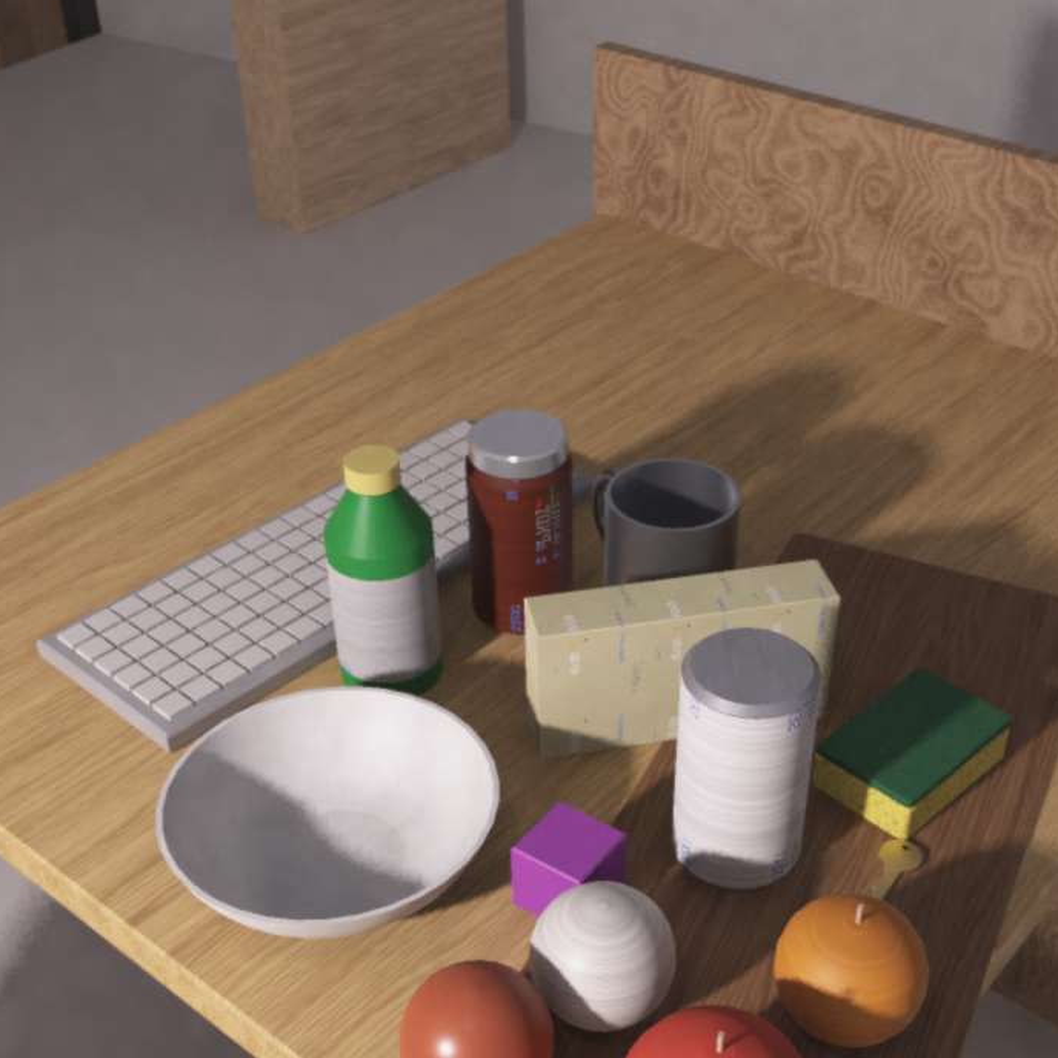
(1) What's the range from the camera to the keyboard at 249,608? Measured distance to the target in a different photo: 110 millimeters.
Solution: About 935 millimeters
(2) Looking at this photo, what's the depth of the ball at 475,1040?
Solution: About 626 millimeters
